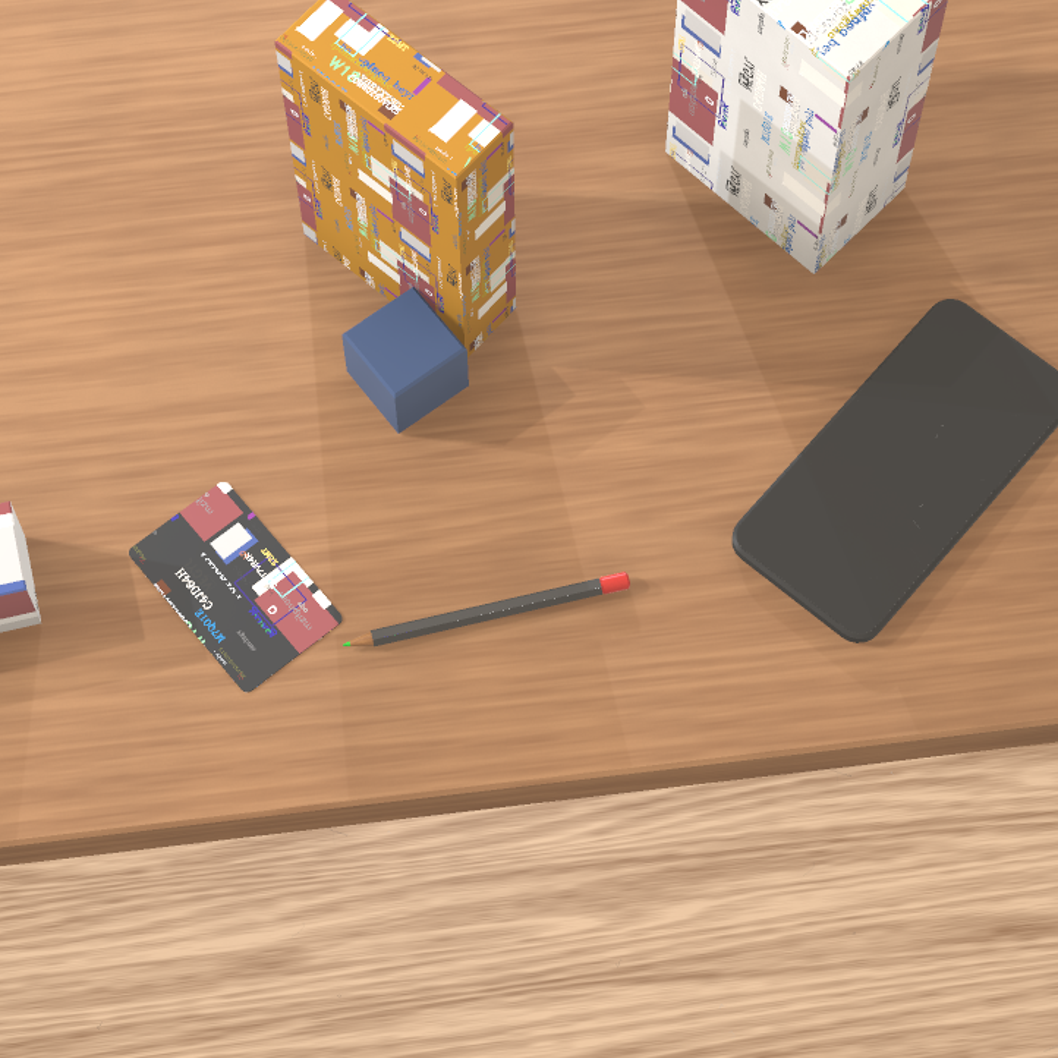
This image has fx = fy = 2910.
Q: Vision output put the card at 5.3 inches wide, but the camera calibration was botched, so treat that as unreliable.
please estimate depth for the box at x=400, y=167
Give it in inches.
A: 46.8 inches
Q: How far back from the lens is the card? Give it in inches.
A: 49.6 inches
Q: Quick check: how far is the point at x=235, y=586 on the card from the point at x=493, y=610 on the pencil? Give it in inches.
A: 4.5 inches
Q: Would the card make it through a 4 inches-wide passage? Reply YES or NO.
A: YES
